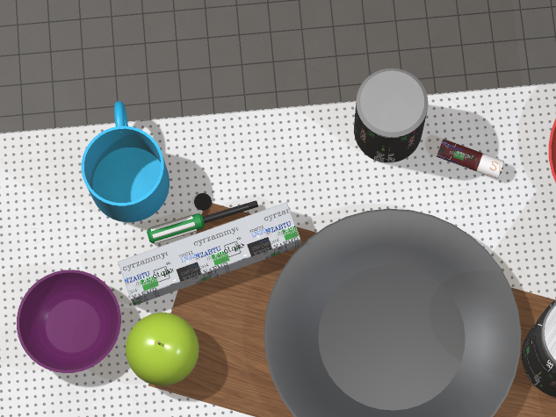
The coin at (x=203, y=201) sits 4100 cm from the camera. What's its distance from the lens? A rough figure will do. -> That 4100 cm doesn't fit this picture. I'd estimate 187 cm.
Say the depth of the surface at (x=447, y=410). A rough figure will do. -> 181 cm.
